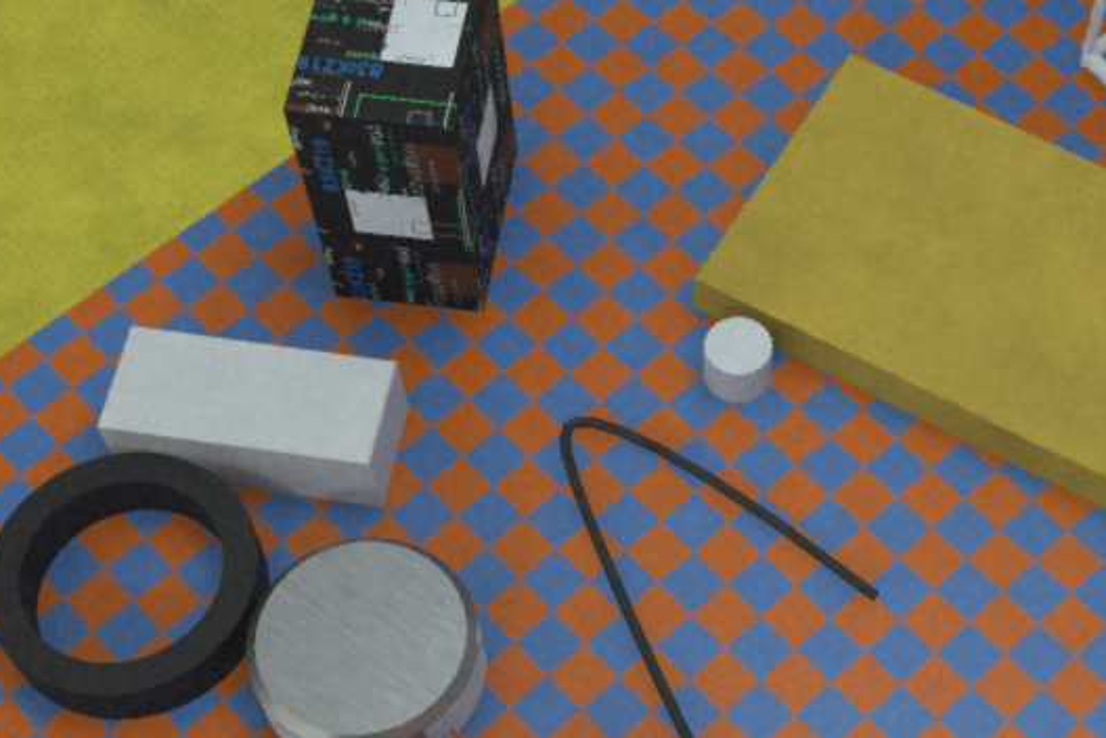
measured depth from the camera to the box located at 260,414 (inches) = 30.4
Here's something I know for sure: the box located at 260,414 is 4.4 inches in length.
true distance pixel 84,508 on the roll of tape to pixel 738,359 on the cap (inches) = 10.3
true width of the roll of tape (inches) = 3.9
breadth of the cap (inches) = 1
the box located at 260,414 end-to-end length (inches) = 4.4
